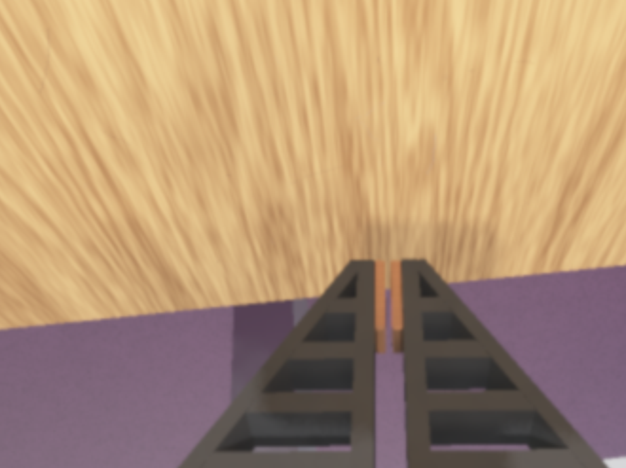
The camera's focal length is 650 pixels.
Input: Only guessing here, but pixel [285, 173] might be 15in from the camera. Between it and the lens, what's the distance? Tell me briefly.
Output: 12in or so.
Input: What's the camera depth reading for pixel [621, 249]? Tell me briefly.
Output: 15.3in, roughly.
